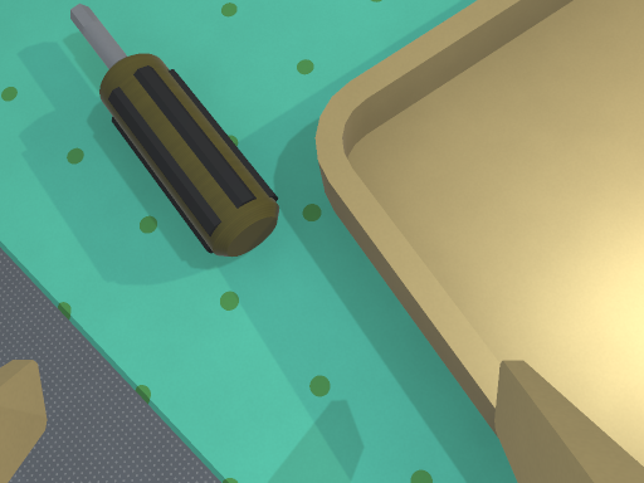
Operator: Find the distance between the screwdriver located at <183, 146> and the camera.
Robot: 6.3 in
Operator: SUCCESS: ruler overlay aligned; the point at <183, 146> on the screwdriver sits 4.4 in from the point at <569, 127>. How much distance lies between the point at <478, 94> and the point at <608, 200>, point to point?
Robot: 1.9 in
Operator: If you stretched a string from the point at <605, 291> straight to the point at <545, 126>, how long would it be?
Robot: 2 in
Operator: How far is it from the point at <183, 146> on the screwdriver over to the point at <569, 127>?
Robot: 4.4 in
